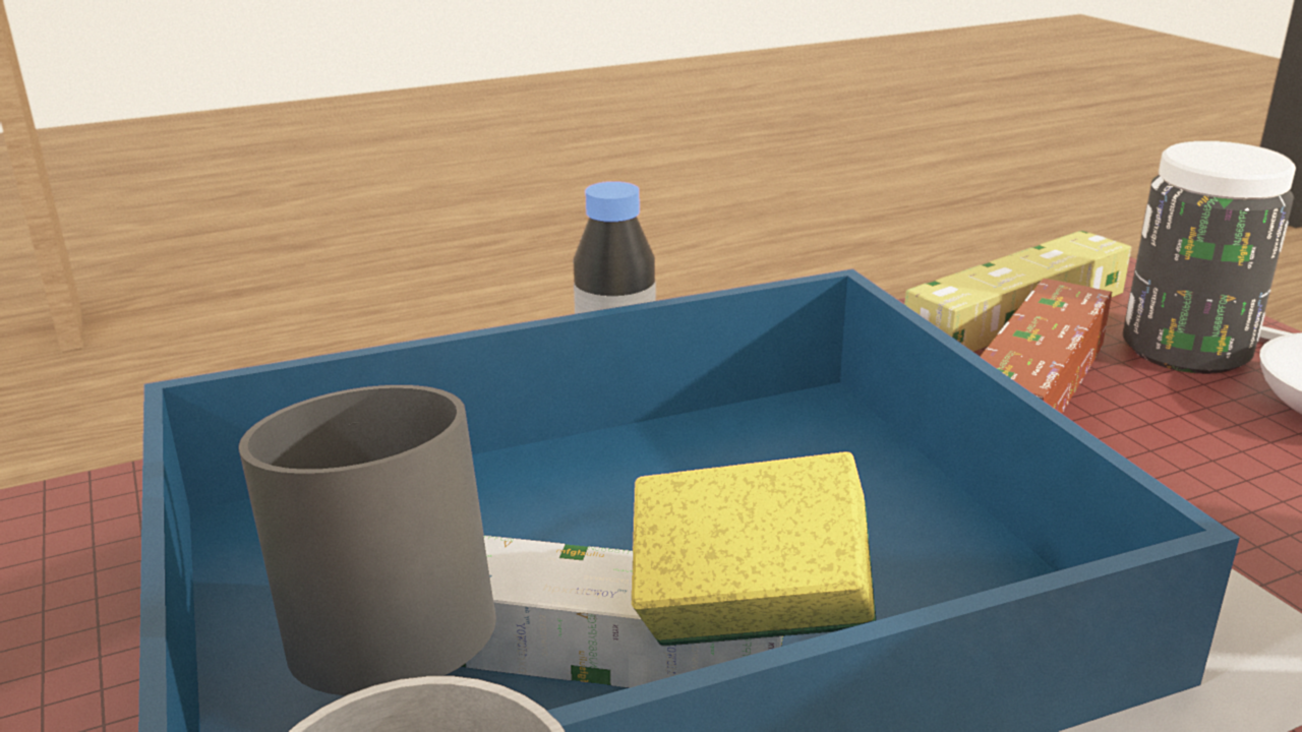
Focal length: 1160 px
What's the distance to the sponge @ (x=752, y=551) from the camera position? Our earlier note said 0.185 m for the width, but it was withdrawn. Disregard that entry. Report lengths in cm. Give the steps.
Real size ≈ 8.9 cm
Endpoints: (633, 561), (868, 539)
Size in pixels = sqrt((868 - 633)^2 + (561 - 539)^2) = 236 px
Distance from the camera = focal length * real size / size in pixels = 1160 * 8.9 / 236 = 43.7 cm
